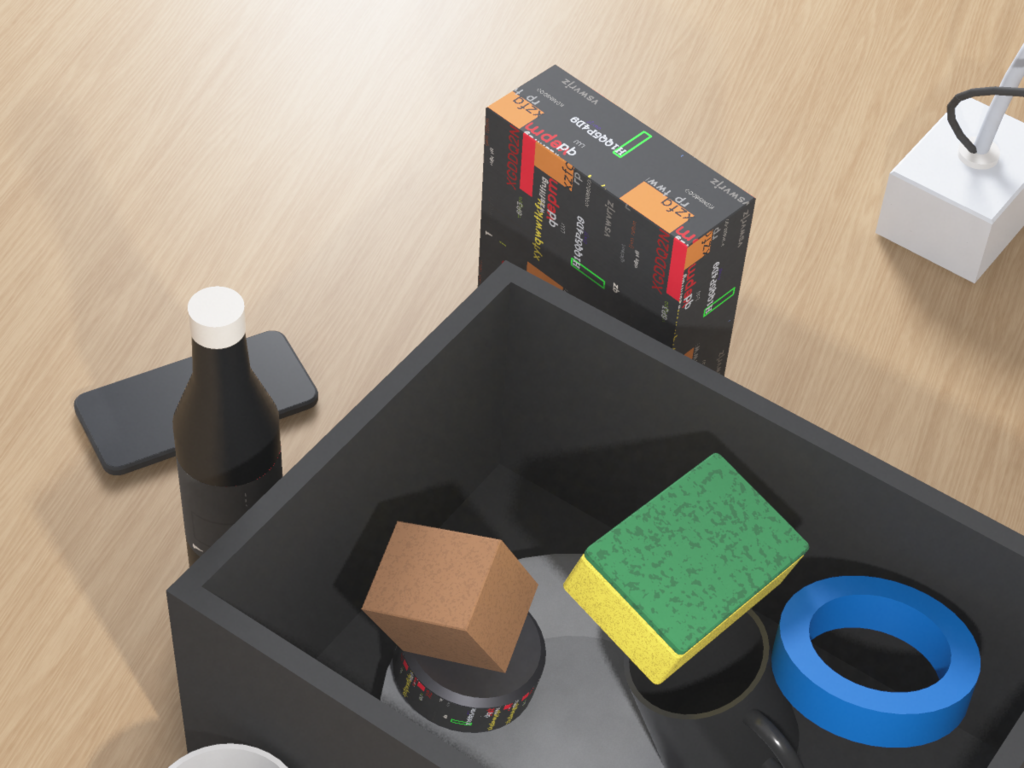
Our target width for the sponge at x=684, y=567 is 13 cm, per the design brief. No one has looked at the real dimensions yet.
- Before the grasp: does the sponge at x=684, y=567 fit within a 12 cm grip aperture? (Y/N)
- Y.
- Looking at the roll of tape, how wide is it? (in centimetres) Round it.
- Approximately 11 cm.
